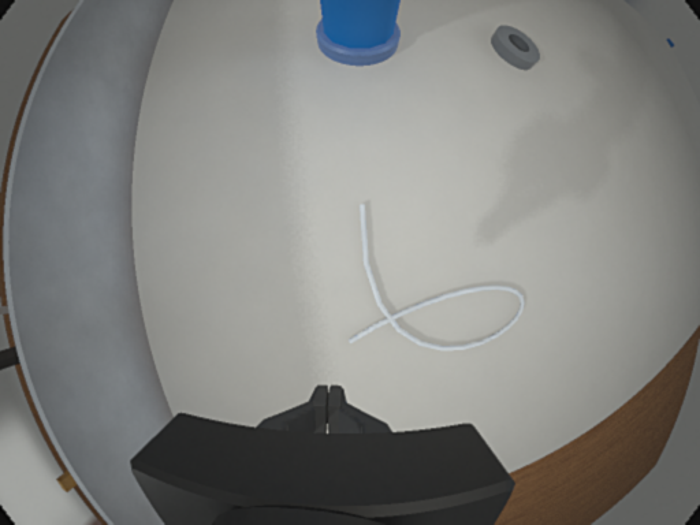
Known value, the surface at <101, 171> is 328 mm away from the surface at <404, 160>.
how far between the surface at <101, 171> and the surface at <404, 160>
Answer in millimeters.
328 mm
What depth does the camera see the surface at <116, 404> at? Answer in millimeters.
170 mm
